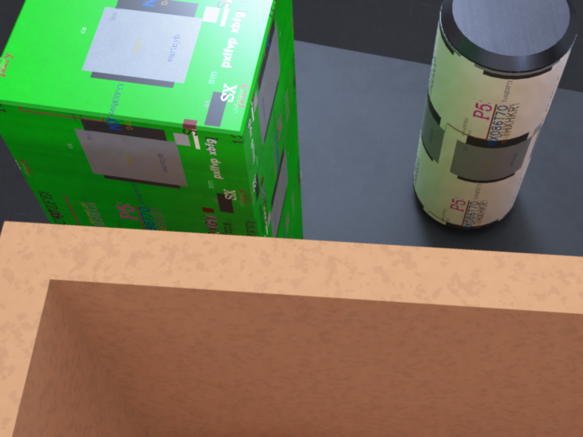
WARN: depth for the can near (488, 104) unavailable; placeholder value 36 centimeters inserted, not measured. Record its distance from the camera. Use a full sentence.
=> The camera is separated from the can near (488, 104) by 35.1 centimeters.
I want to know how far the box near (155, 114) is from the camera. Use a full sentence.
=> The range from the camera to the box near (155, 114) is 23.1 centimeters.
